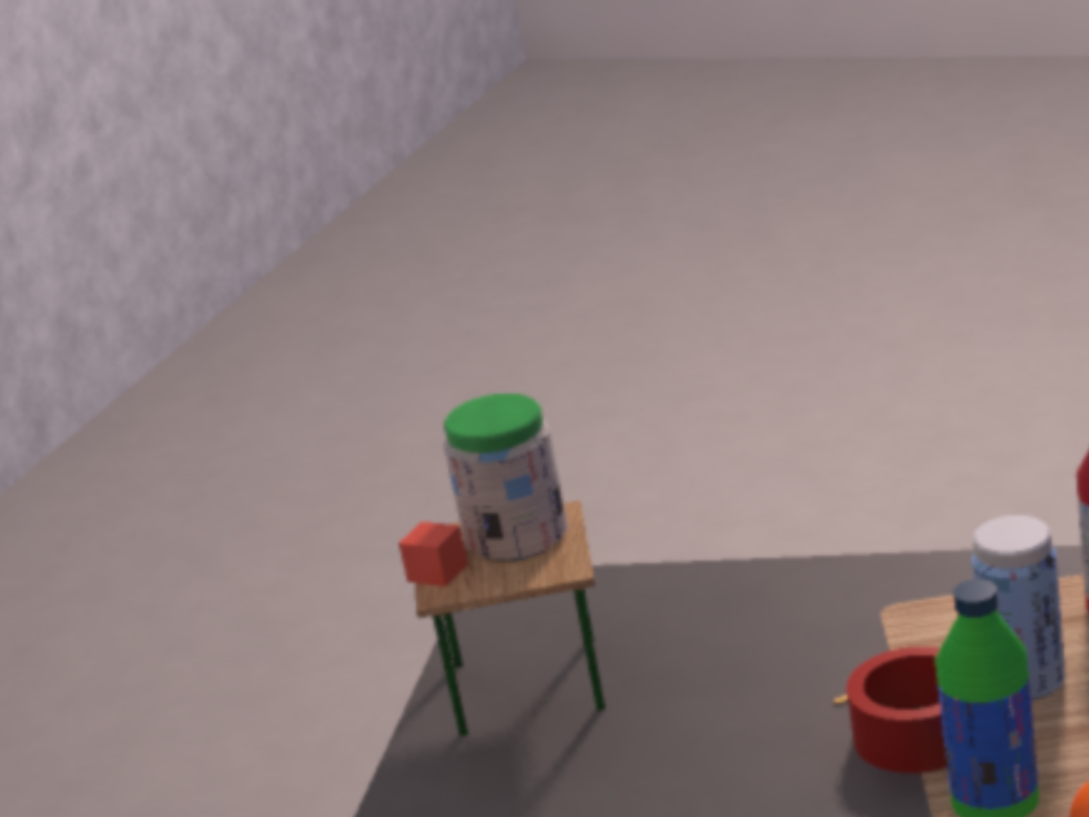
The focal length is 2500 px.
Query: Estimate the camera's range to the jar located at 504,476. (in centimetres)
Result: Maybe 190 centimetres.
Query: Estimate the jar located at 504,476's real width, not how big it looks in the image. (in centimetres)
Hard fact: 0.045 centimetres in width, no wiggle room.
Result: I think there's been a mix-up: it looks like 8 centimetres, not 0.045 centimetres.
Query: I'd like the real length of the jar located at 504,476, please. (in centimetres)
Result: My estimate is 13 centimetres.
